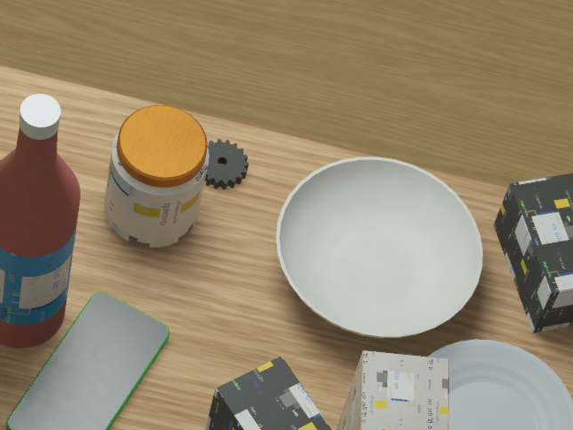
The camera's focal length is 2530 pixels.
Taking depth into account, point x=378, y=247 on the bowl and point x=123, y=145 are 0.26 m apart.
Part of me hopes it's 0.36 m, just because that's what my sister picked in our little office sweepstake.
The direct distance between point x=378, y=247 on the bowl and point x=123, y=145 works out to 0.26 m.
